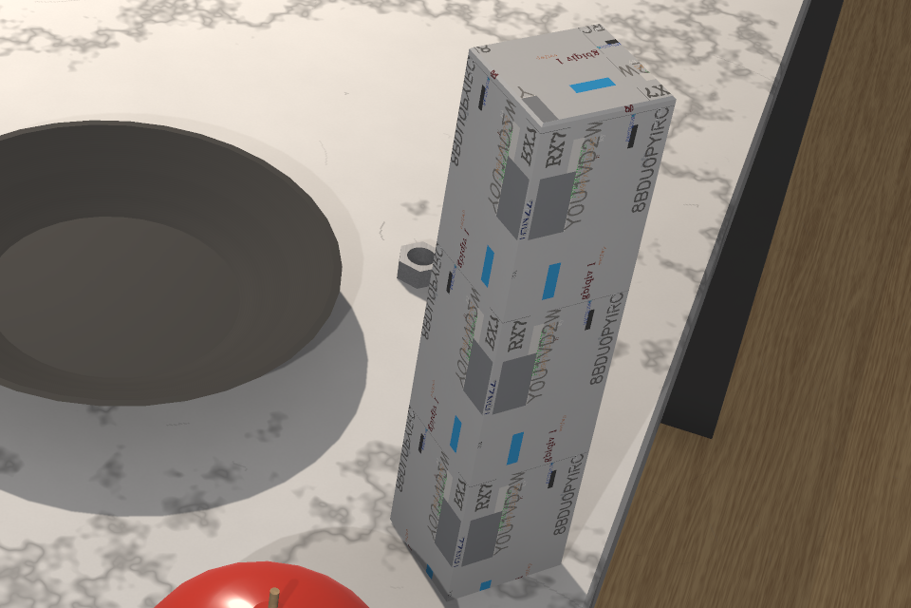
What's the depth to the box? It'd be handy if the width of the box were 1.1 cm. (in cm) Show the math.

Actual span: about 5.7 cm
Endpoints: (428, 296), (619, 328)
Span in the image = sqrt((619 - 428)^2 + (328 - 296)^2) = 194 px
Focal length: about 2050 px
Distance from the camera = focal length * actual span / span in the image = 2050 * 5.7 / 194 = 60.2 cm
